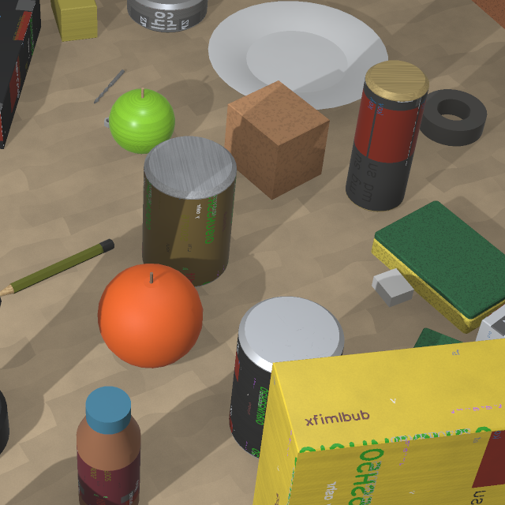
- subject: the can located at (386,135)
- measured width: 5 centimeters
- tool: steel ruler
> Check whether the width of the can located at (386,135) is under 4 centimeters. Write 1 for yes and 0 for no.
0
